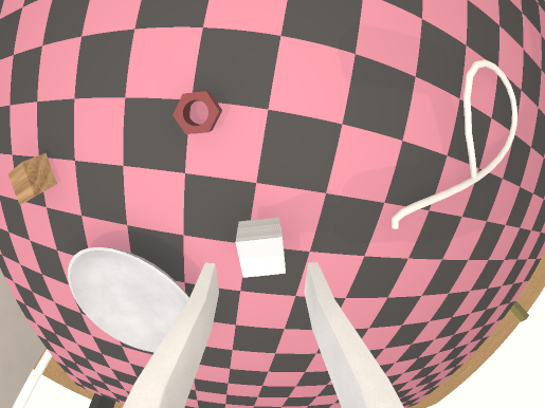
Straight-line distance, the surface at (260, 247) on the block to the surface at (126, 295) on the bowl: 16.2 cm.
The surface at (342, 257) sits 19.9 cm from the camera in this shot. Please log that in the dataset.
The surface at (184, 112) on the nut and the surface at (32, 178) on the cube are 14.6 cm apart.
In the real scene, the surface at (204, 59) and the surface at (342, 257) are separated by 18.5 cm, point to point.
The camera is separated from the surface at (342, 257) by 19.9 cm.
